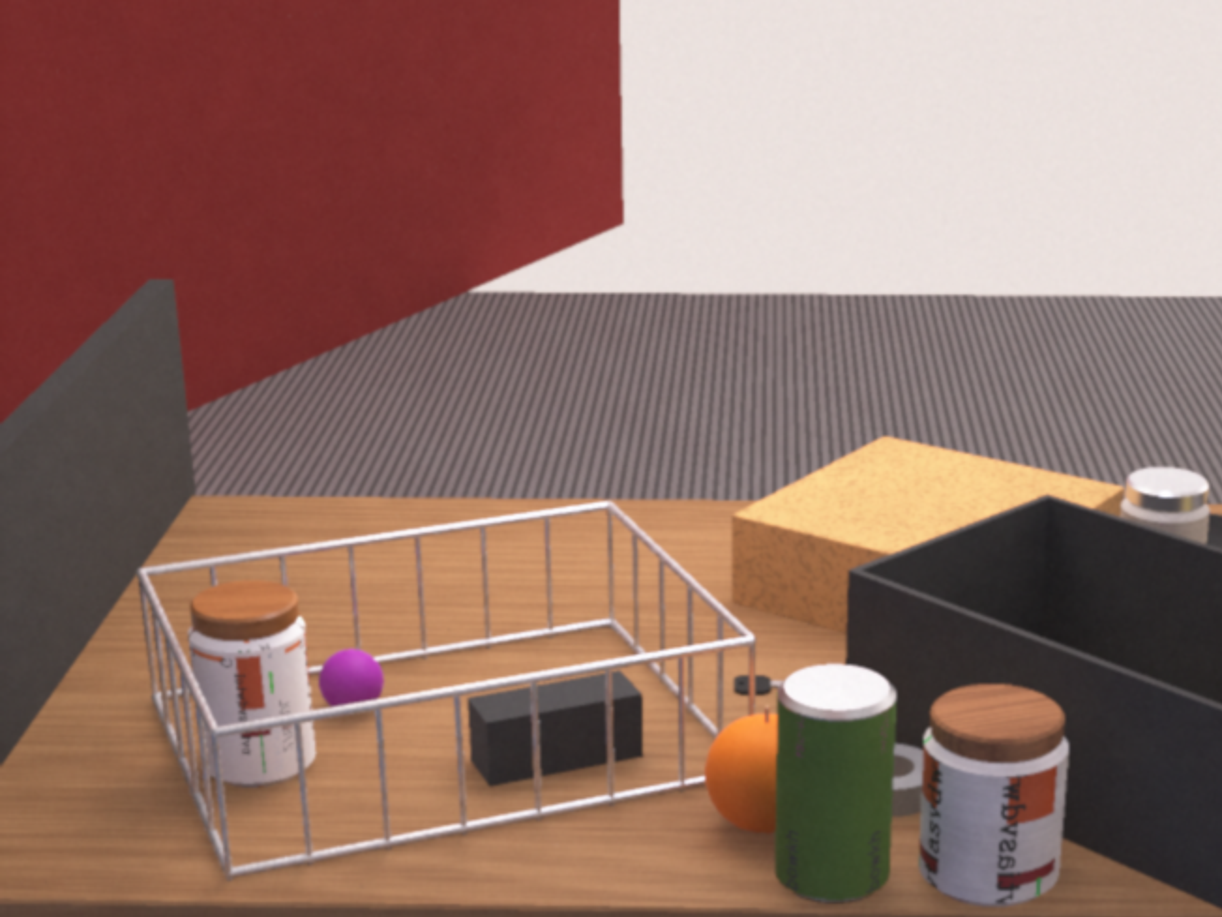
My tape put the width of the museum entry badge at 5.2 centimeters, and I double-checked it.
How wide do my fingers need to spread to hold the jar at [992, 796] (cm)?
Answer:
Around 7.8 centimeters
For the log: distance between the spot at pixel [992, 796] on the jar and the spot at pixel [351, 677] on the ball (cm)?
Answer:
Around 46.1 centimeters
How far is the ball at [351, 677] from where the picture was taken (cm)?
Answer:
Around 142.6 centimeters
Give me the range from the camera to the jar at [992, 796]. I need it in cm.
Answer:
Around 119 centimeters
